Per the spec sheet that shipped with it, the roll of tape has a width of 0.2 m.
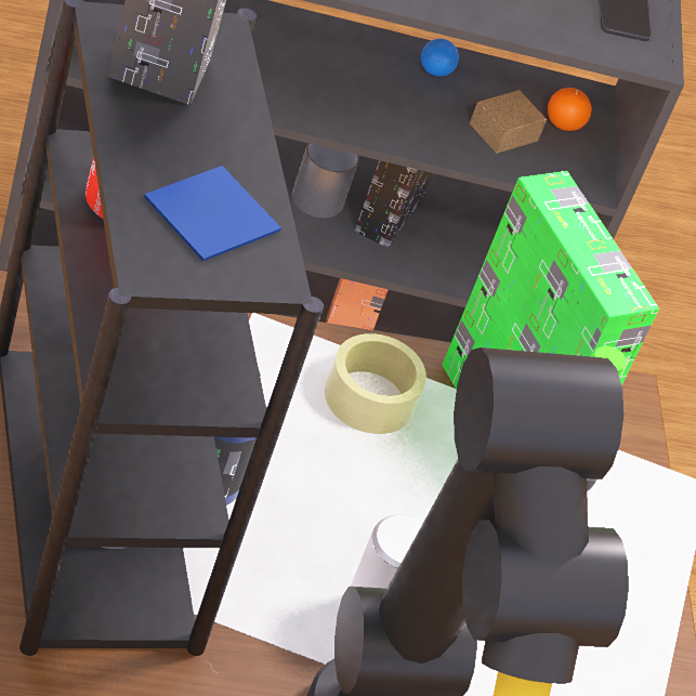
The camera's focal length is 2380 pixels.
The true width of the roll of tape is 0.2 m.
